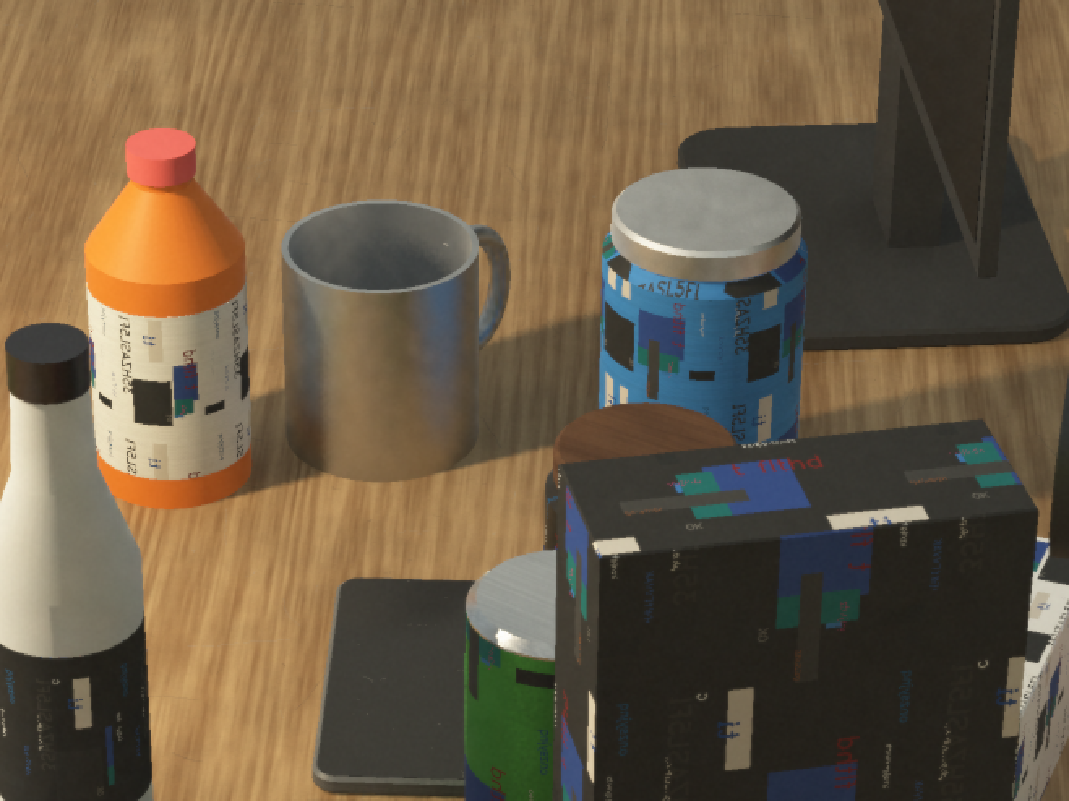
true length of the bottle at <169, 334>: 0.17 m
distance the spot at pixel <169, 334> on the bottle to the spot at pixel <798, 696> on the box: 0.43 m
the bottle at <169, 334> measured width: 0.07 m
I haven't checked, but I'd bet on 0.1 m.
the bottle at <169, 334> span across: 0.07 m
